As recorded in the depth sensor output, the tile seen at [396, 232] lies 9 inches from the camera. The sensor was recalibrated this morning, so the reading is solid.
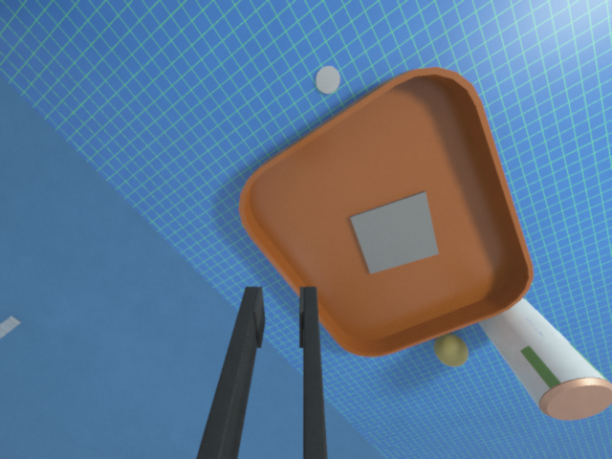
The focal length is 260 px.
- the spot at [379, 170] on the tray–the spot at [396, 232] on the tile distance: 2.3 inches
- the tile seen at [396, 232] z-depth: 9 inches
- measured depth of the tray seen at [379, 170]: 8.2 inches
